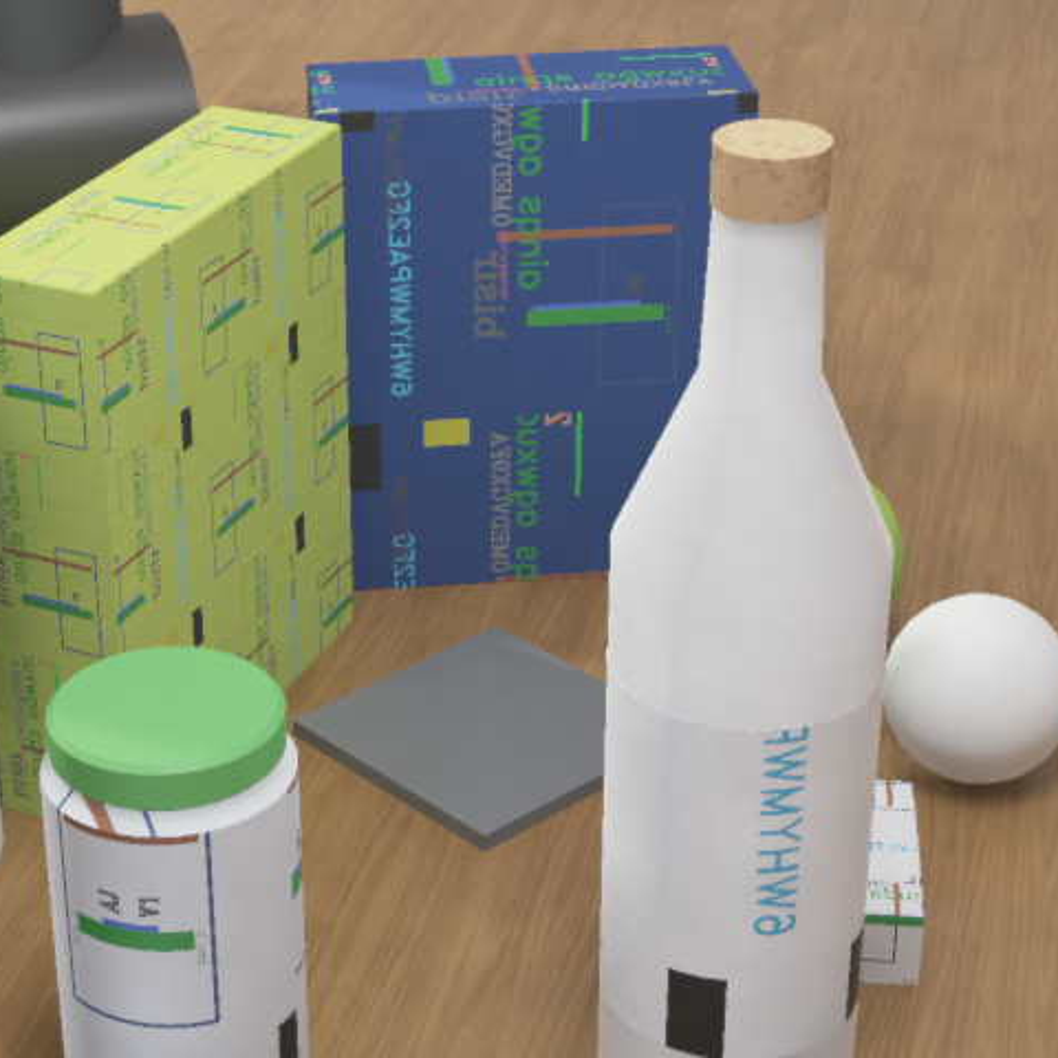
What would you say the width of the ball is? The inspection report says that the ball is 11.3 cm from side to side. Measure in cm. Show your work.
True size = 11.3 cm (from the question)
There's nothing to calculate: the width is 11.3 cm.
